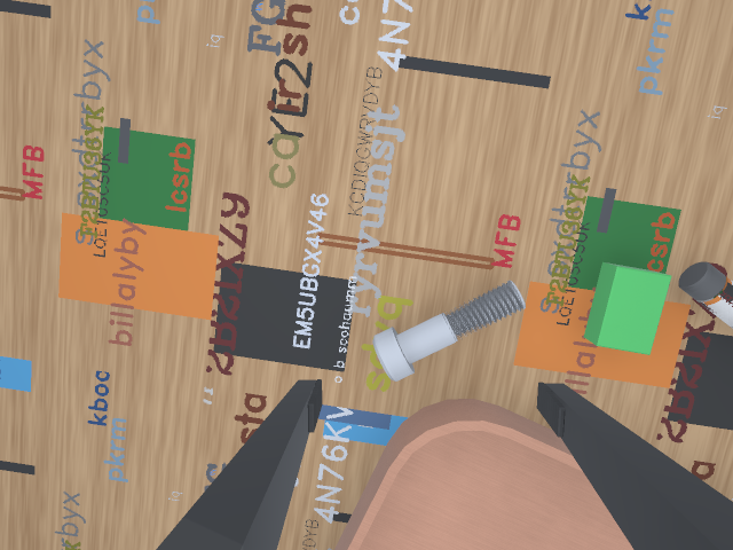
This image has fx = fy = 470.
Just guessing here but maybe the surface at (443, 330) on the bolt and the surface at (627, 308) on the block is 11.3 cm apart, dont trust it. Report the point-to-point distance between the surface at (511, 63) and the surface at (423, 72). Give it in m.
0.041
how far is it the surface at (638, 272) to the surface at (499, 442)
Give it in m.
0.109
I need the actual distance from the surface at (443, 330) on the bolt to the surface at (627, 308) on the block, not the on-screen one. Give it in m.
0.086
